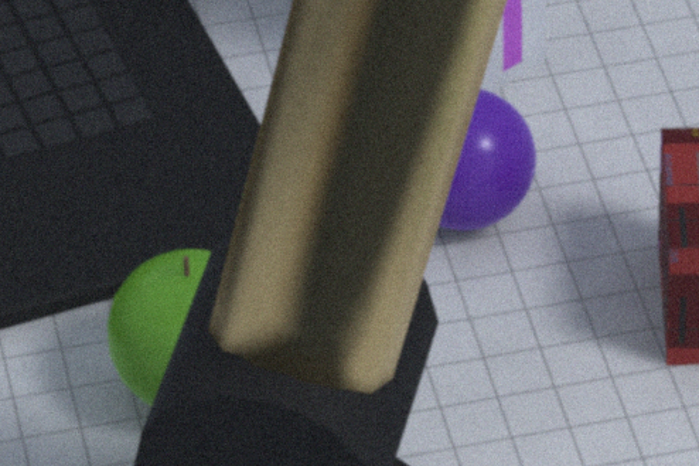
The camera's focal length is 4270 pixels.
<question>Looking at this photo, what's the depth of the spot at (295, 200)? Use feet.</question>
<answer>Estimated at 5.3 ft.</answer>
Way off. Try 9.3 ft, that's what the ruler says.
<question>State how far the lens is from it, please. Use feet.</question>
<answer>That's given as 9.3 ft.</answer>
